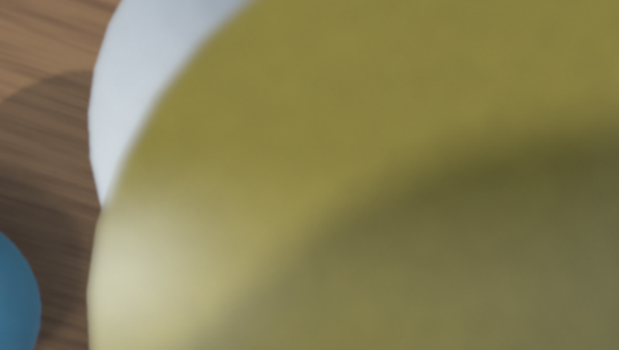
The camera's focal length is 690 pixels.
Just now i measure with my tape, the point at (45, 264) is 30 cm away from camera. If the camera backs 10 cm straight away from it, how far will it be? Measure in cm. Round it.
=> It works out to 40 cm.
